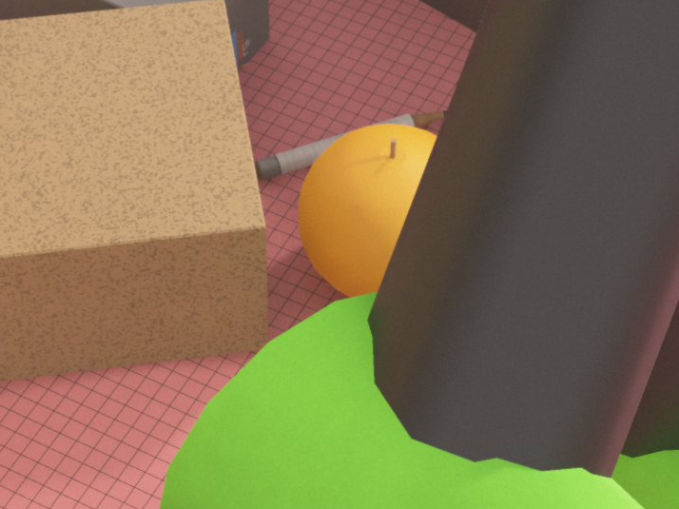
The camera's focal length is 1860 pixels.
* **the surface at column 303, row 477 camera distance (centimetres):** 40
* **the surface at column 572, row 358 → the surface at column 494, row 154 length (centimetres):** 5
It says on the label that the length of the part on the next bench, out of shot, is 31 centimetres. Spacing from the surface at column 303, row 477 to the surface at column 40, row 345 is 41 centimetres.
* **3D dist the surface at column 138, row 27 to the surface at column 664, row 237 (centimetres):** 47
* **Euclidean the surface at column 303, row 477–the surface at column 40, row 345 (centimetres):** 41
